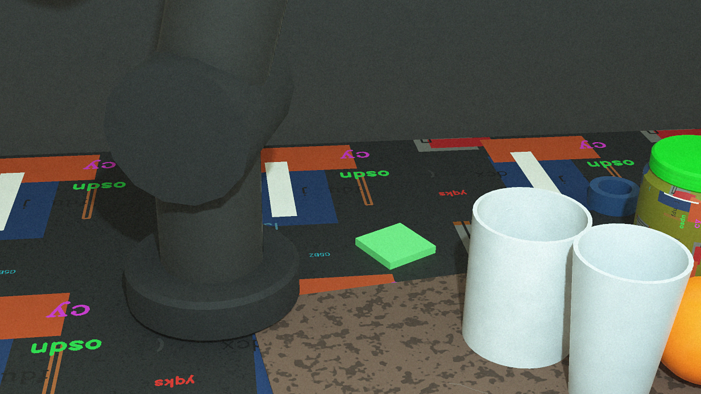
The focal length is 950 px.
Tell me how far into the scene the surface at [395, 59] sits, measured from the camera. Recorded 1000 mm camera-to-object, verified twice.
1000 mm

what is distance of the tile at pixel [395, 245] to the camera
721 mm

